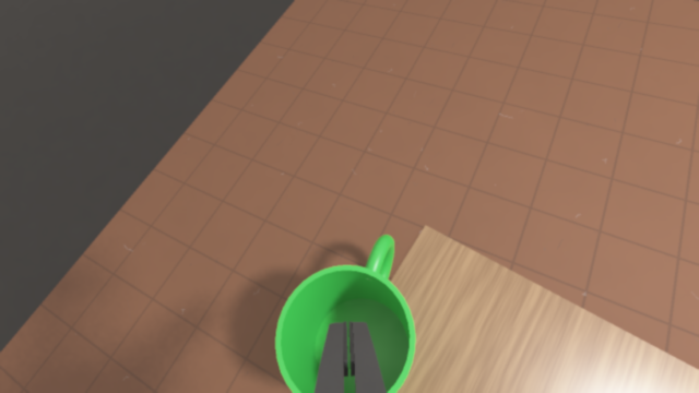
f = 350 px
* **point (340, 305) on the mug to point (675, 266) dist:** 263 millimeters
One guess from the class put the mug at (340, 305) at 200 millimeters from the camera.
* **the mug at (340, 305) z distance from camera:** 286 millimeters
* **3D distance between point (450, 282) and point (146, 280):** 279 millimeters
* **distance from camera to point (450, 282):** 286 millimeters
